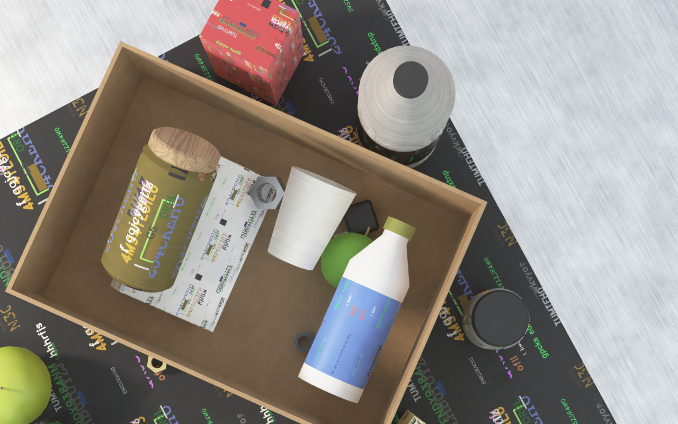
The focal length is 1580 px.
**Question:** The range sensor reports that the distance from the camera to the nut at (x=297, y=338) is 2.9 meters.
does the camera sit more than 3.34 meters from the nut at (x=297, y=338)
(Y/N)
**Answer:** N

